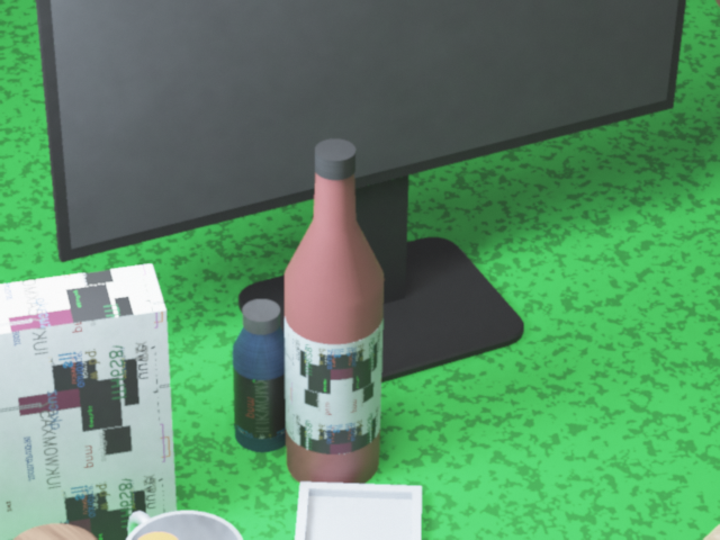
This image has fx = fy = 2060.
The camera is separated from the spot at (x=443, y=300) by 1.84 m.
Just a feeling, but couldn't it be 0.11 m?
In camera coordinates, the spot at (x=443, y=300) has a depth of 1.84 m.
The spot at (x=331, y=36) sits 1.64 m from the camera.
